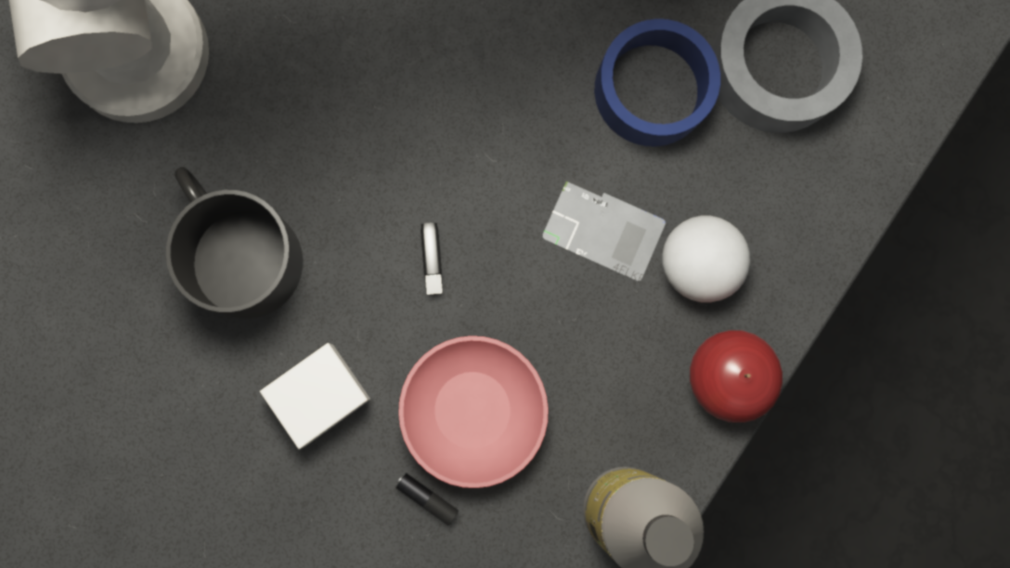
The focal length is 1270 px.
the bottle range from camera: 819 mm.
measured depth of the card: 1023 mm.
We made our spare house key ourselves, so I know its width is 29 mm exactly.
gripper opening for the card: 53 mm.
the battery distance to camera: 975 mm.
